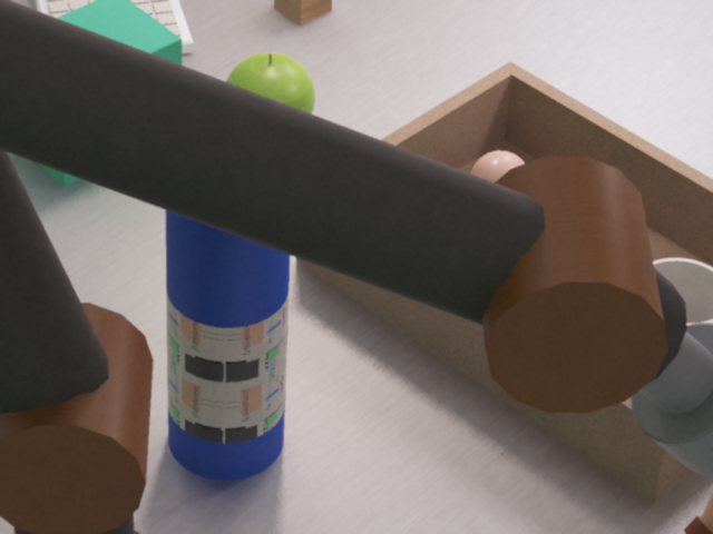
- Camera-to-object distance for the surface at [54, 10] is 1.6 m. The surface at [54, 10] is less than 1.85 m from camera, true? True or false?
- true
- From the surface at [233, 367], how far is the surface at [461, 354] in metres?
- Straight line: 0.18 m.
